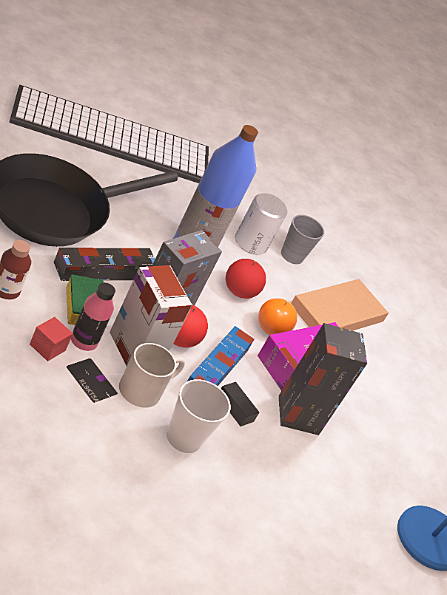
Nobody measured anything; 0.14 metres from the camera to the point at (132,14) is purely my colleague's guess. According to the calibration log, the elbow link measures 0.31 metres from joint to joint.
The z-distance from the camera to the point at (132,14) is 2.95 metres.
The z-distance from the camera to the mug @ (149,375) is 1.98 metres.
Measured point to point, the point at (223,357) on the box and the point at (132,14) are 1.16 metres apart.
